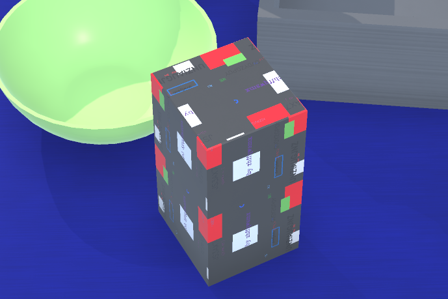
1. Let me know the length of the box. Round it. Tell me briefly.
The span of the box along its longest direction is 15 cm.
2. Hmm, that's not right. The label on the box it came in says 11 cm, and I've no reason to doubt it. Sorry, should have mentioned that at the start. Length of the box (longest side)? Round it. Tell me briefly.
The longest visible dimension of the box is 11 cm.
